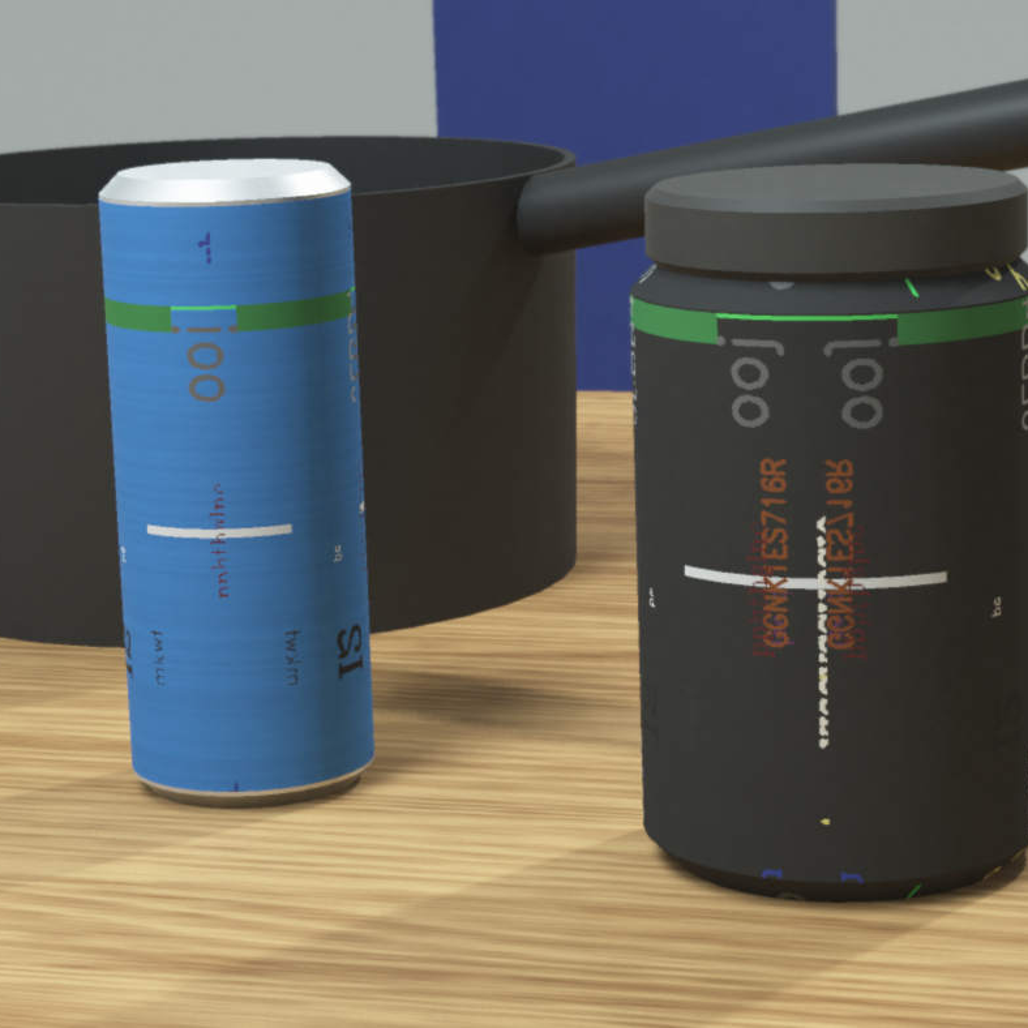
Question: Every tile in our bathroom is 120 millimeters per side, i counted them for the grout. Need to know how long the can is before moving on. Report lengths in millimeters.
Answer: 136

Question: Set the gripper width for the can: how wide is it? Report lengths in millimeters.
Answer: 52

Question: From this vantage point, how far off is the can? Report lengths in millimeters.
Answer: 648

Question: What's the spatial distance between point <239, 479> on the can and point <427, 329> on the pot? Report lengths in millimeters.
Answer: 169

